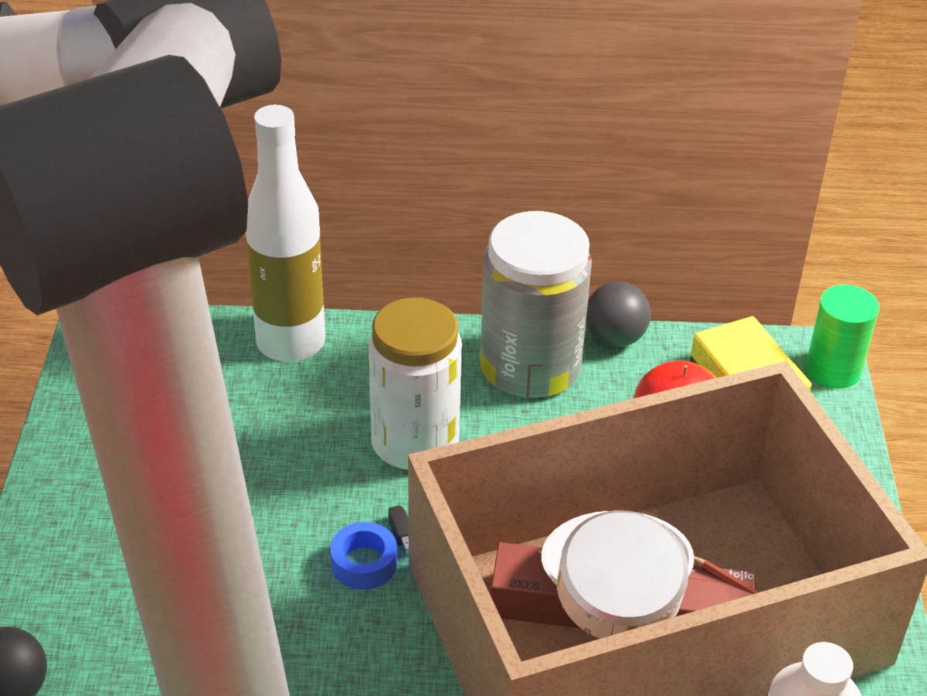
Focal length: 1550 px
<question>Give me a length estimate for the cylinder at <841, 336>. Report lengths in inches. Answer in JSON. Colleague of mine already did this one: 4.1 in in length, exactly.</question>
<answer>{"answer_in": 4.1}</answer>
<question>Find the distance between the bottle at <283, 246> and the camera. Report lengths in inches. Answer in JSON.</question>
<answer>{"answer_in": 58}</answer>
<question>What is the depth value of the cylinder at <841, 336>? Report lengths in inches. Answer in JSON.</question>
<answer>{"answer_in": 59.7}</answer>
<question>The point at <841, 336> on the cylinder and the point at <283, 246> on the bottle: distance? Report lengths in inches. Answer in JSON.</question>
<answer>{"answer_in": 21.6}</answer>
